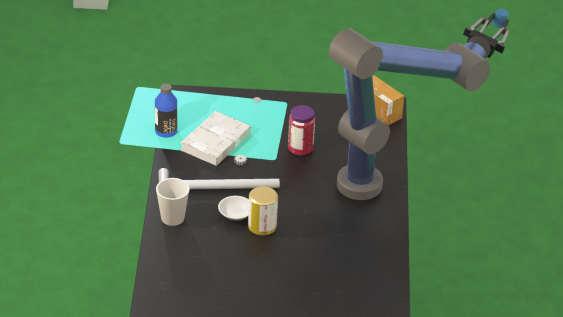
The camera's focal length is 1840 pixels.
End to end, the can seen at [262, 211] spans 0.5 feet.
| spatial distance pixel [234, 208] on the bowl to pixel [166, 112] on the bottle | 1.4 feet. |
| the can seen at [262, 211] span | 0.5 feet. |
